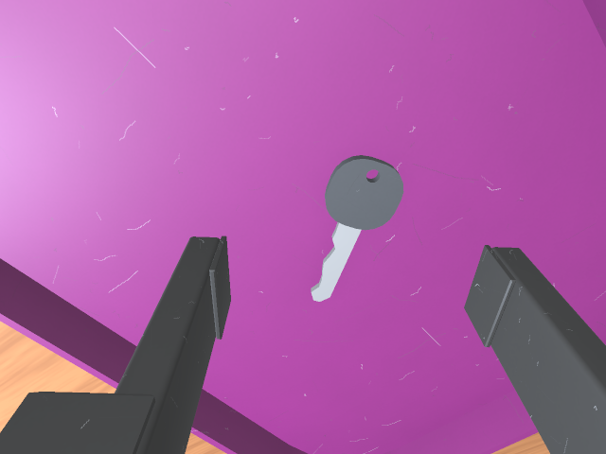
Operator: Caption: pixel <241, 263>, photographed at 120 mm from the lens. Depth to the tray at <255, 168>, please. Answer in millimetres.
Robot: 105 mm.
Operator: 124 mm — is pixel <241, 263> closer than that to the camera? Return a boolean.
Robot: True
